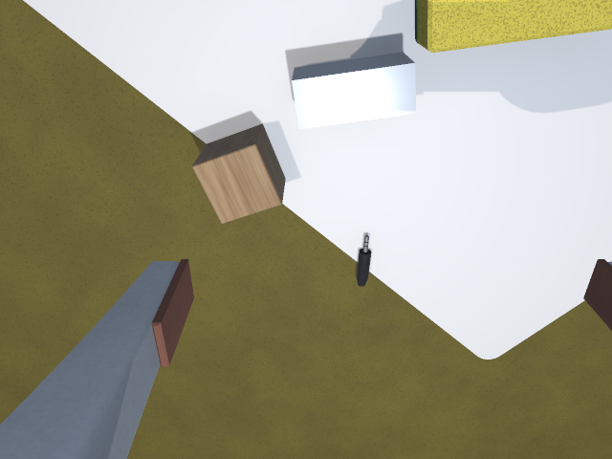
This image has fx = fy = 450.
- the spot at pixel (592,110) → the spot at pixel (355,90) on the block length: 166 mm
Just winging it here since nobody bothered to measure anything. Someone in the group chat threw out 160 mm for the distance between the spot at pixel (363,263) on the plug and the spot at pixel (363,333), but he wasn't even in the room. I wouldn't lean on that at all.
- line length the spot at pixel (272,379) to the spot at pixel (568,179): 303 mm
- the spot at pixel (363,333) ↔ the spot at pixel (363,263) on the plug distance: 83 mm
